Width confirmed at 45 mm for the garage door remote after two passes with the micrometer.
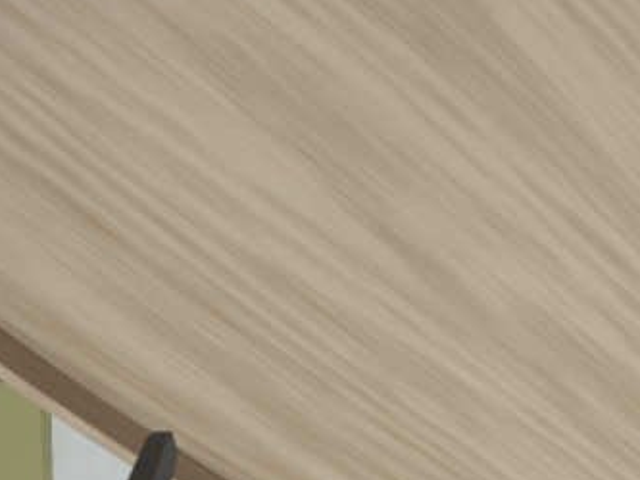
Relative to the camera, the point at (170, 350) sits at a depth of 197 mm.
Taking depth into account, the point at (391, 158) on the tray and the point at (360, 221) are 16 mm apart.
